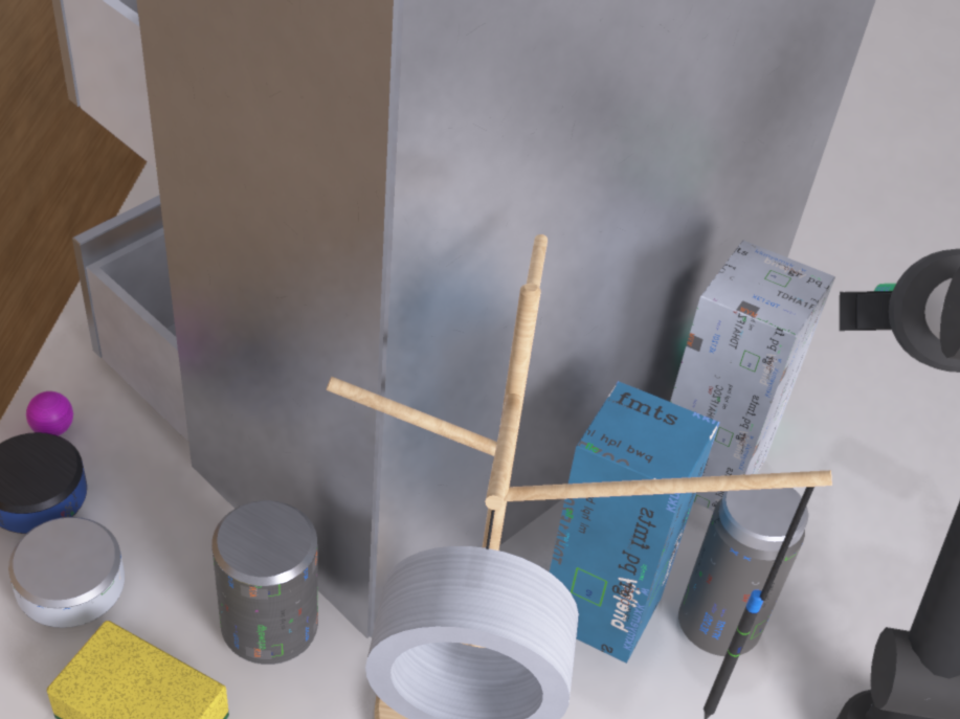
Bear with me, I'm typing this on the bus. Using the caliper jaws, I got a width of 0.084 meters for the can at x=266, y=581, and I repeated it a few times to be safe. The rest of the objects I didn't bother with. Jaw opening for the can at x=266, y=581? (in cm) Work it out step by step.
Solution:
Actual span = 8.4 cm (as stated)
No estimate is needed, so the answer is 8.4 cm.
